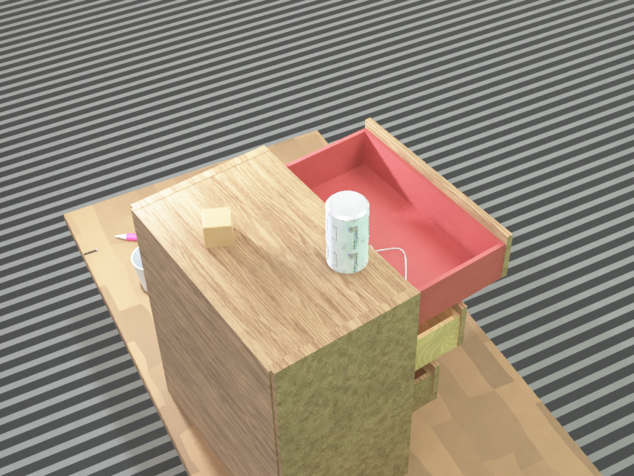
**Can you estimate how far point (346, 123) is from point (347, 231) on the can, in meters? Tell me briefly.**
Straight-line distance, point (347, 231) on the can to point (346, 123): 2.31 meters.

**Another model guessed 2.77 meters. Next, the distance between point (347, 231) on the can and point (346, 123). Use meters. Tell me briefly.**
The vector from point (347, 231) on the can to point (346, 123) has a length of 2.31 meters.

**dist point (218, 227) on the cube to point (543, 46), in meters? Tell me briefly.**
Measured point to point, point (218, 227) on the cube and point (543, 46) are 2.85 meters apart.

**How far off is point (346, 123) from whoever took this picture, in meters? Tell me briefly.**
The distance between the lens and point (346, 123) is 3.79 meters.

